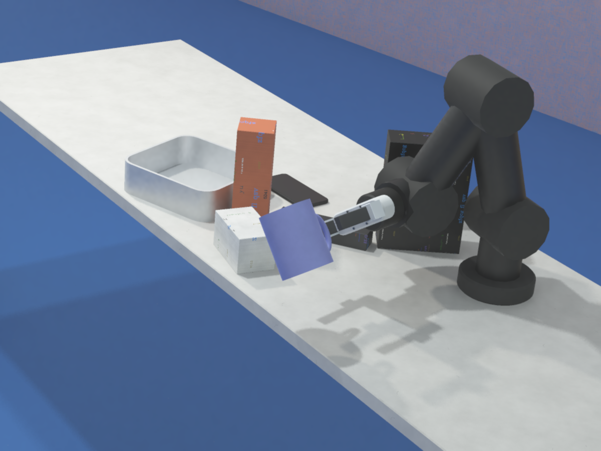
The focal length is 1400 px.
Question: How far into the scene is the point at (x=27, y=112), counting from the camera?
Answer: 3.17 m

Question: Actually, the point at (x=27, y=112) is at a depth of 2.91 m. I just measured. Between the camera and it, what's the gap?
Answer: 2.91 m

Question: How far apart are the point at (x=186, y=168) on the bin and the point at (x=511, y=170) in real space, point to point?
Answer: 0.74 m

